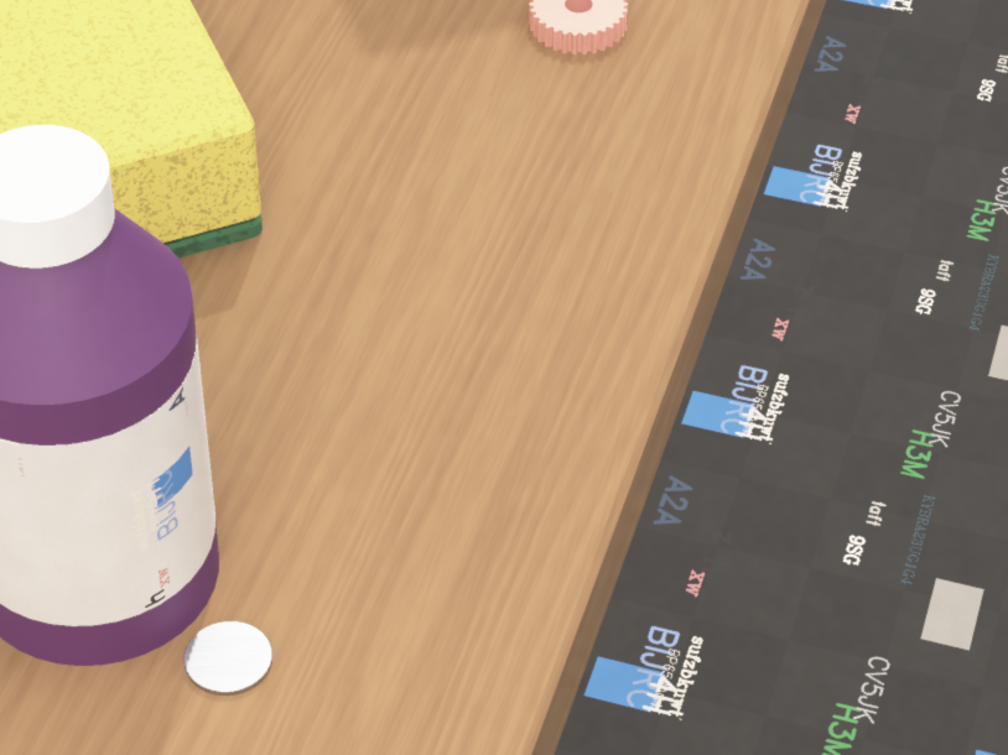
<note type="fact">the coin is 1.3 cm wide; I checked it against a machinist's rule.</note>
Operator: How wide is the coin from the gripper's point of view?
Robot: 1.3 cm
